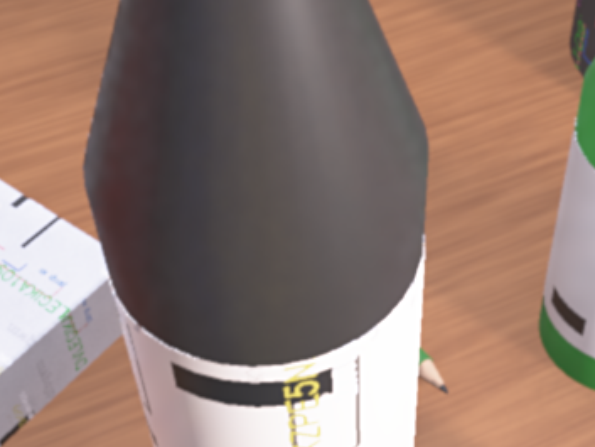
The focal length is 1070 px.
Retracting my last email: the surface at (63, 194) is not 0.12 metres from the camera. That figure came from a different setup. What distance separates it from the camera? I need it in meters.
0.375

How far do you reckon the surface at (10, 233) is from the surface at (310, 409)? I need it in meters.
0.161

